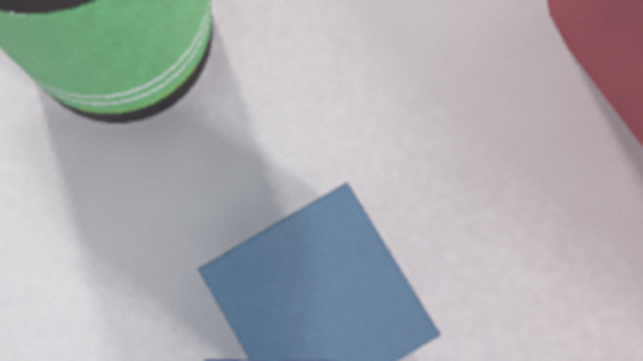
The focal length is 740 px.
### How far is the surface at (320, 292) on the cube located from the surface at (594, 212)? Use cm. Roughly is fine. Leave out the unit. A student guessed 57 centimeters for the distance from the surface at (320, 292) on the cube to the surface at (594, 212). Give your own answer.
9

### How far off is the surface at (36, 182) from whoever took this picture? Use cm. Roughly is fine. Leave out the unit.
20

